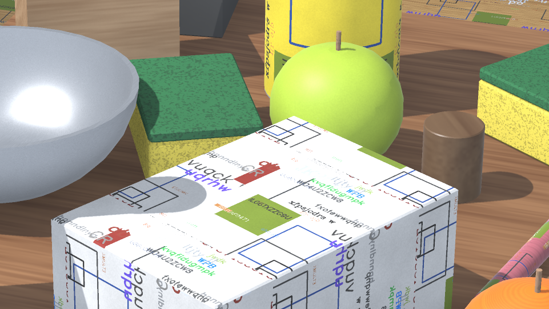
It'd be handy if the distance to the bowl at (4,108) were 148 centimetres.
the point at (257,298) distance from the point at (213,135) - 21 centimetres
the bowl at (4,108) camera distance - 115 centimetres
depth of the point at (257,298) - 89 centimetres
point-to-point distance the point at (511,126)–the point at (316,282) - 26 centimetres
